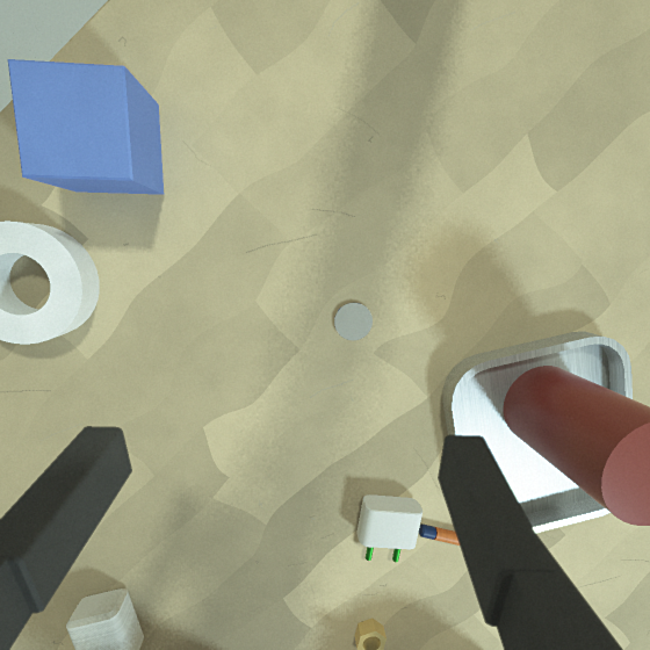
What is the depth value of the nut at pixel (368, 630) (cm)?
The nut at pixel (368, 630) is at a depth of 27.4 centimetres.
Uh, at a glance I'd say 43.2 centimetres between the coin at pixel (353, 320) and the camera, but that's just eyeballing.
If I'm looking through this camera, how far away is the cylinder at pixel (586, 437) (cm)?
The cylinder at pixel (586, 437) is at a depth of 18.8 centimetres.
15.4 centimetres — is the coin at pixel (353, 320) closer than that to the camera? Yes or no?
No.
